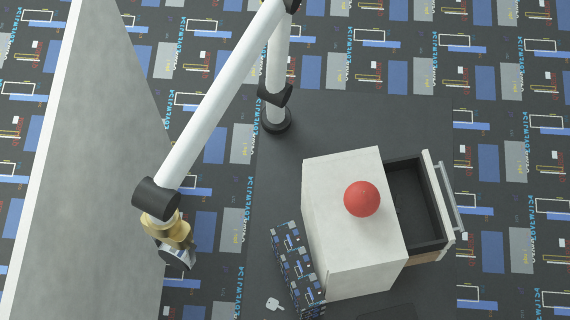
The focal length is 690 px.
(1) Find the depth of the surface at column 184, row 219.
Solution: approximately 8.1 feet
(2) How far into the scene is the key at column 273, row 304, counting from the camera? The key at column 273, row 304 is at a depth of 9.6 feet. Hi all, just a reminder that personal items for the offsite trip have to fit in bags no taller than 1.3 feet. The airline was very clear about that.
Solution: 9.6 feet
